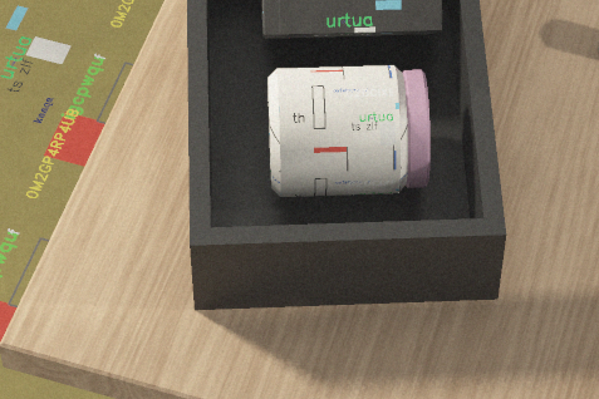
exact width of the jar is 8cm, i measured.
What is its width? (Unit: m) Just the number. 0.08
